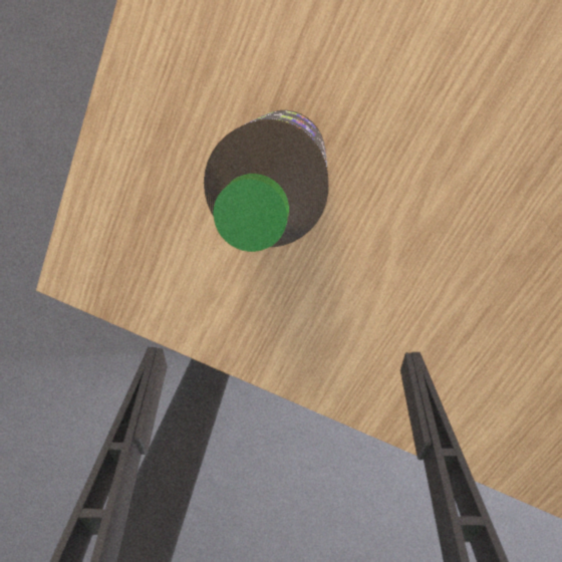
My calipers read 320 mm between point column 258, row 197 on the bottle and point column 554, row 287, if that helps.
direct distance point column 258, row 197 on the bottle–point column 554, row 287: 320 mm
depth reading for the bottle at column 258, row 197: 187 mm
